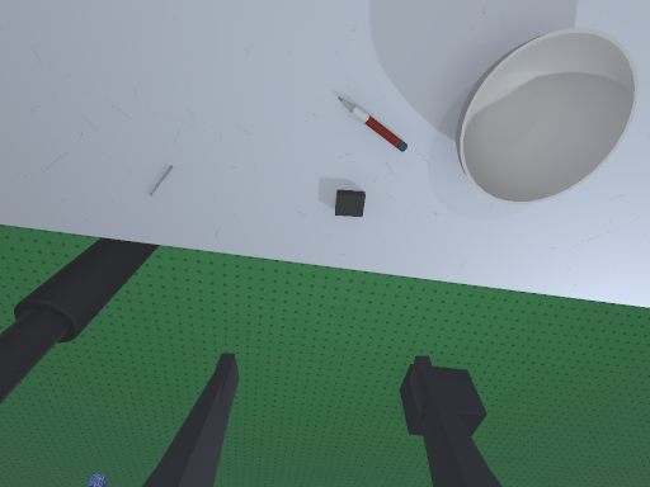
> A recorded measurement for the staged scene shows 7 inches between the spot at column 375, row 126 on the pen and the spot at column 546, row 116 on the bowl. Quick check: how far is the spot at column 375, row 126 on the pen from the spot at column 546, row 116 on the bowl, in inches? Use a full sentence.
The vector from the spot at column 375, row 126 on the pen to the spot at column 546, row 116 on the bowl has a length of 7 inches.
